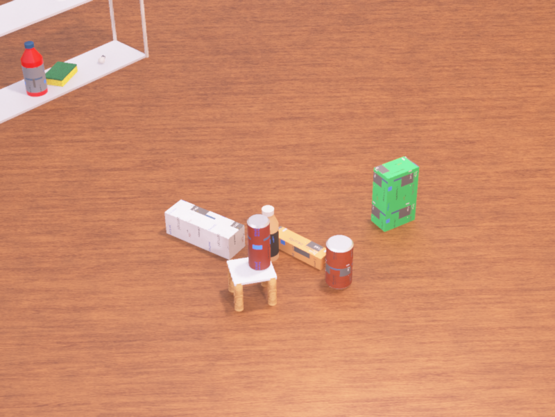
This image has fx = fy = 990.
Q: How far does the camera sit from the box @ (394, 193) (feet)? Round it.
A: 8 ft
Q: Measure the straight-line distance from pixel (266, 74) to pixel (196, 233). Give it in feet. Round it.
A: 3 ft
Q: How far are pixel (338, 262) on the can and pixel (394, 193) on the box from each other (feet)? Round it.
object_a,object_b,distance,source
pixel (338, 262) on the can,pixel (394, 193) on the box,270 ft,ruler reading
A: That 270 ft doesn't fit this picture. I'd estimate 1 ft.
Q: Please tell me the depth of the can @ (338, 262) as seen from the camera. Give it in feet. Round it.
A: 8 ft
